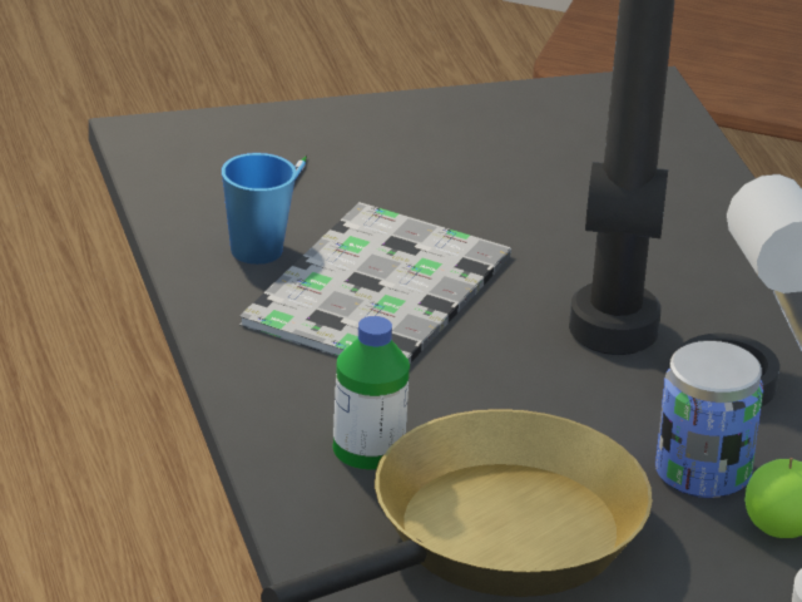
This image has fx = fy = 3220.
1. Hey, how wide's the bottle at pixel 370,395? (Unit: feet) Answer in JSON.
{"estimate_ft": 0.2}
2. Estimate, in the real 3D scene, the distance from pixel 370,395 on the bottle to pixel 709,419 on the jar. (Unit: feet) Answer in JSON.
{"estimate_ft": 1}
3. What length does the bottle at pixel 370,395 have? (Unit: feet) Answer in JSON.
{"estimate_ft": 0.5}
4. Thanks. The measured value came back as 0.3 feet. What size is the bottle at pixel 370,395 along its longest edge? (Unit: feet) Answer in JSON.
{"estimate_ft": 0.3}
